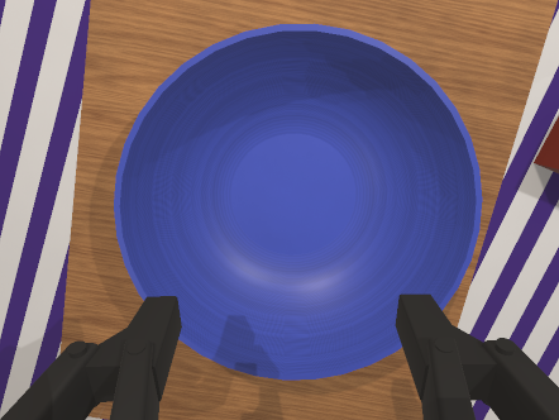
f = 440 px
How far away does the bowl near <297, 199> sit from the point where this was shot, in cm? 26.9 cm.
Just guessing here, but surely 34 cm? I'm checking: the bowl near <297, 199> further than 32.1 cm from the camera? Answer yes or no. No.
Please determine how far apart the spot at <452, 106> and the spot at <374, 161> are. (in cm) 6.2 cm.
